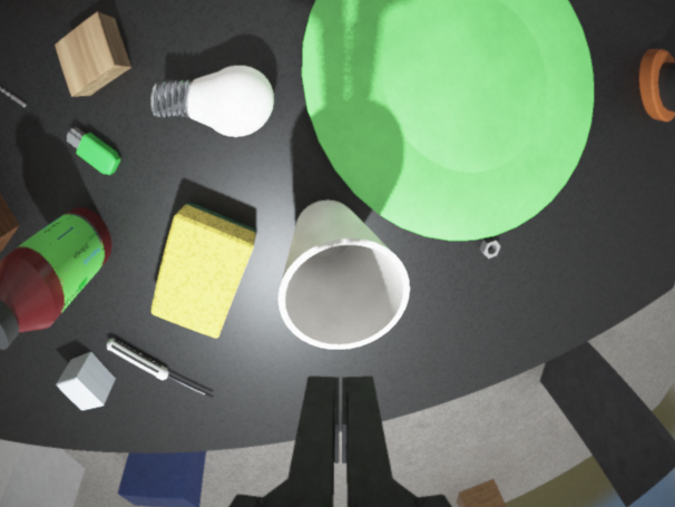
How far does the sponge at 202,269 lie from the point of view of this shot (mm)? 223
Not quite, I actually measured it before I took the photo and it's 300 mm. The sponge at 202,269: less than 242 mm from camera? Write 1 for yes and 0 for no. 0
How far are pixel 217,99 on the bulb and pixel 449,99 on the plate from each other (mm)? 220
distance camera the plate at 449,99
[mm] 293
